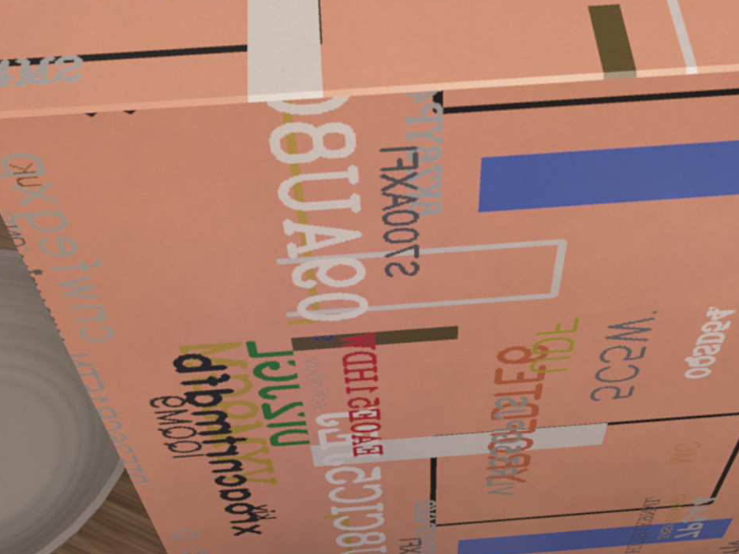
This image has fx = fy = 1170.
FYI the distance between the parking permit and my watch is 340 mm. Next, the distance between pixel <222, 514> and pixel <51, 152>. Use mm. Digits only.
154
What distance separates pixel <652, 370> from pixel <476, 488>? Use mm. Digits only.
72
